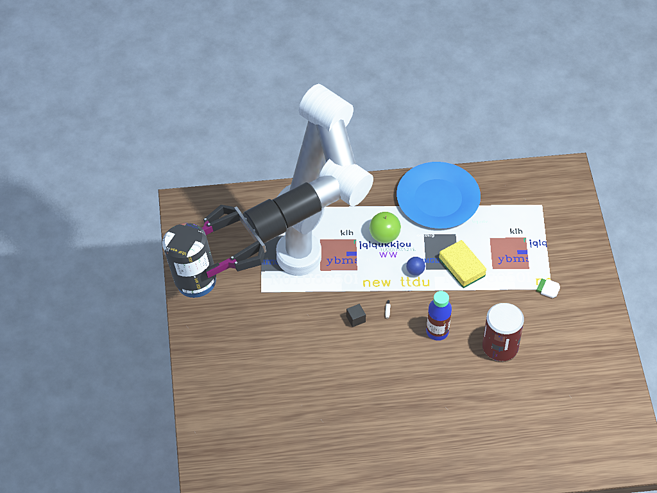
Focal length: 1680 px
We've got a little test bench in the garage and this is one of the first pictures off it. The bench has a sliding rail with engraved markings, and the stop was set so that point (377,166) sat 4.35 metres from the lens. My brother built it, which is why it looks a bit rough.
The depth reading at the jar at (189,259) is 3.01 metres.
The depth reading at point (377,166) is 4.35 metres.
